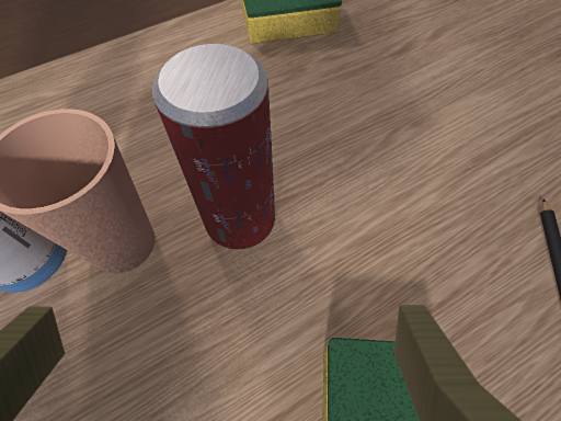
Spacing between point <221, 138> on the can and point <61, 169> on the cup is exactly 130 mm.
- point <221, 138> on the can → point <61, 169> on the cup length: 130 mm.
